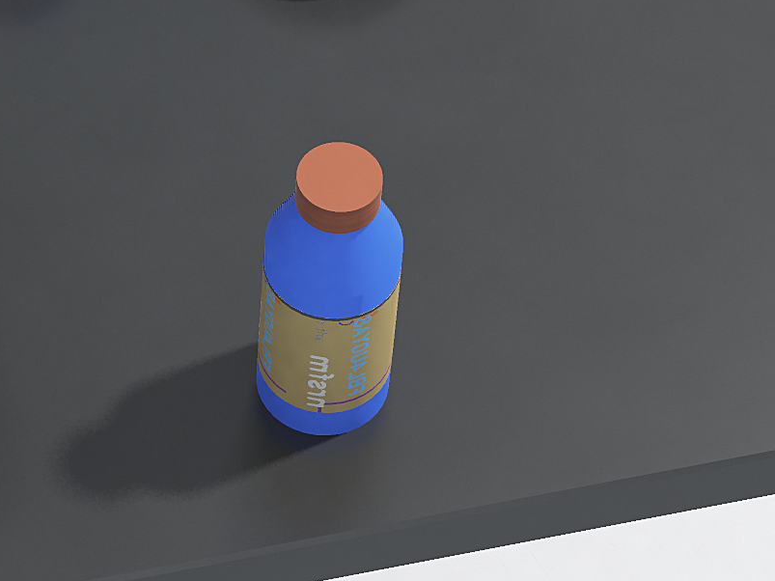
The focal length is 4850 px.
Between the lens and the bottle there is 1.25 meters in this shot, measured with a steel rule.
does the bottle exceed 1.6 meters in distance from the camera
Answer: No.
